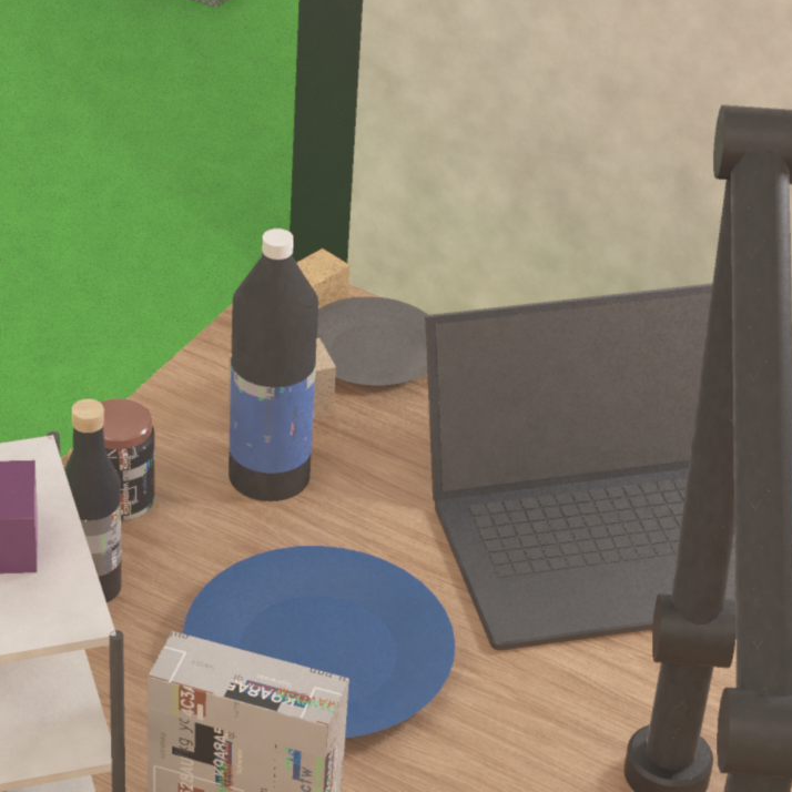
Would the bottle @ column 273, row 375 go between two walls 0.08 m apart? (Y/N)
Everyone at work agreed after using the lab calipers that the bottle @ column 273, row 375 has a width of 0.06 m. Y
